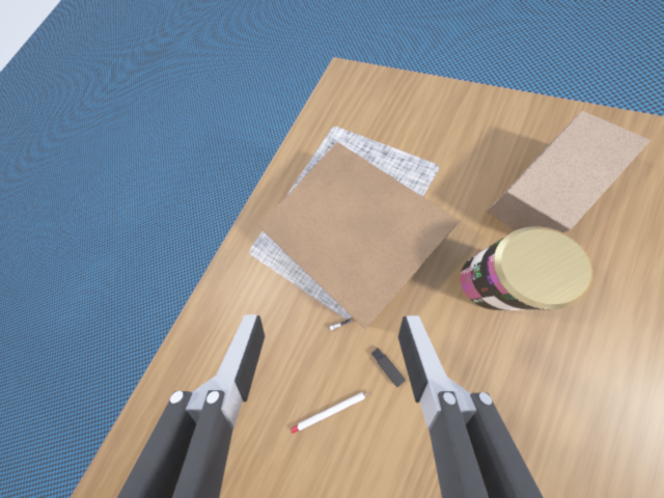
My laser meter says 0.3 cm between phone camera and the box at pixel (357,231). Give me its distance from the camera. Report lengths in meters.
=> About 0.298 m, going by the photo. Is 0.3 cm a typo?
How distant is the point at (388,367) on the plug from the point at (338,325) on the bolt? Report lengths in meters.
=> Just about 0.082 m.
